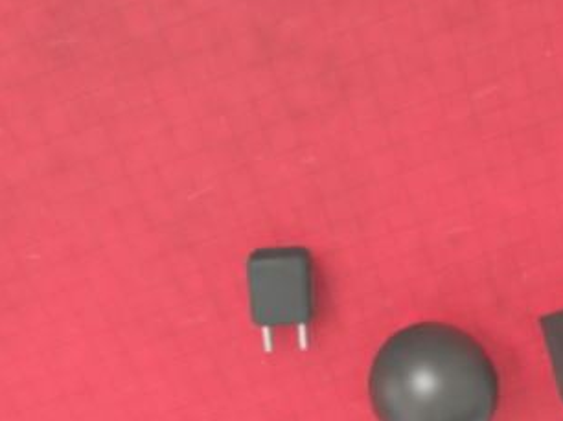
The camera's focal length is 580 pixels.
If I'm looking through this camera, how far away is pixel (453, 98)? Its depth is about 28.7 cm.
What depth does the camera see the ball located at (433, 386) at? Roughly 25.7 cm.
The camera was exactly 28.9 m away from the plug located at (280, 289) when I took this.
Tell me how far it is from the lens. Roughly 28.9 cm. The 28.9 m figure must have the wrong number or unit.
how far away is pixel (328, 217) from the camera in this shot It's 30.6 cm away.
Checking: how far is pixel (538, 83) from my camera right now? Looks like 28.2 cm.
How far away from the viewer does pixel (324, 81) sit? 29.1 cm from the camera.
